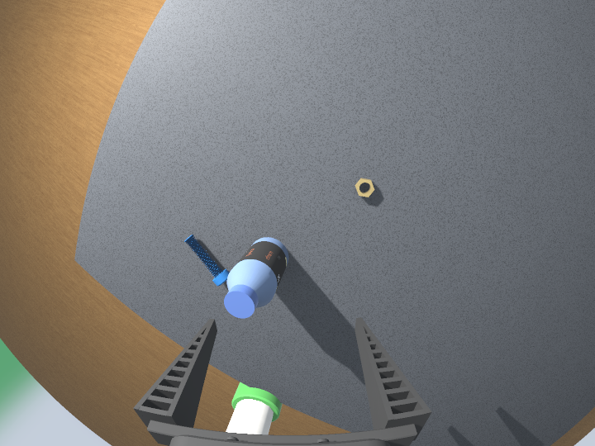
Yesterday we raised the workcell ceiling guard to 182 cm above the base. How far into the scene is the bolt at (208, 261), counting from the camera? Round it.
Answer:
36 cm
